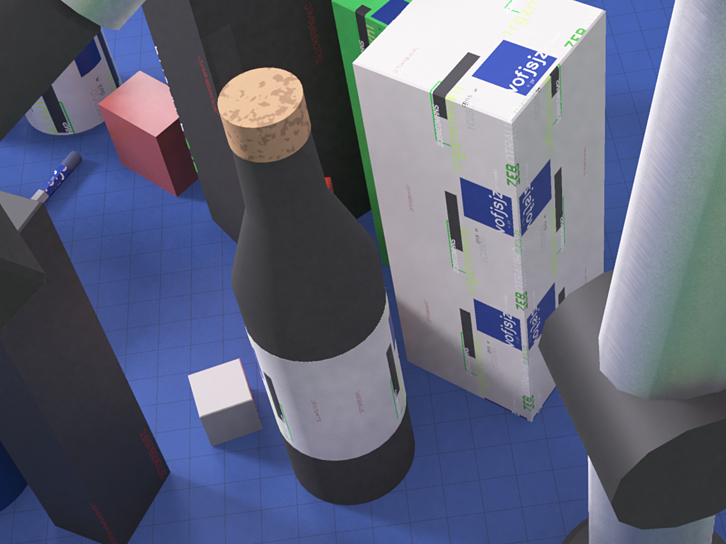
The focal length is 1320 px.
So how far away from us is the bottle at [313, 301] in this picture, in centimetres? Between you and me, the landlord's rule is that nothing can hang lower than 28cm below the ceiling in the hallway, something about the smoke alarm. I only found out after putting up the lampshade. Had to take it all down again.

50.5cm

